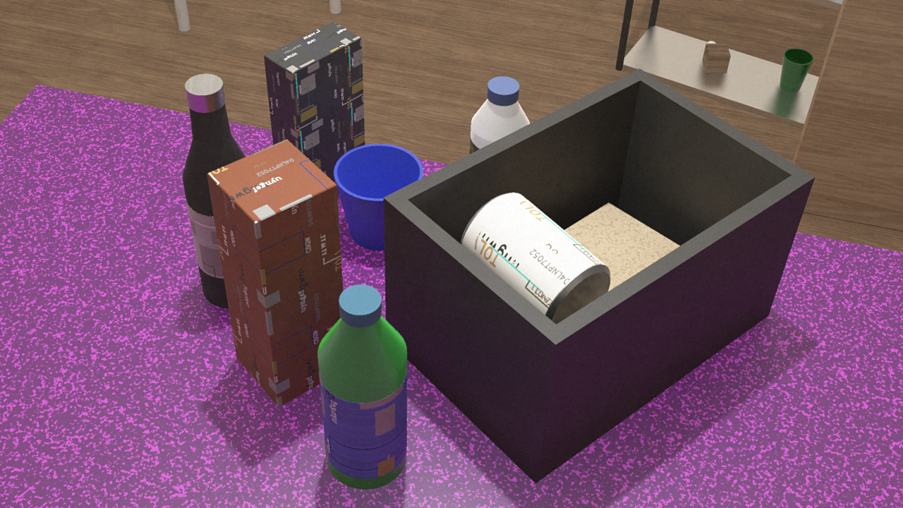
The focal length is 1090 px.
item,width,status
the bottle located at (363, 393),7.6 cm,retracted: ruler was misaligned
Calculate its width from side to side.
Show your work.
Depth ~ 81.4 cm
Edges: (320, 386), (406, 386)
Size in pixels = 406 - 320 = 86 px
Physical size = depth * size in pixels / focal length = 81.4 * 86 / 1090 = 6.4 cm
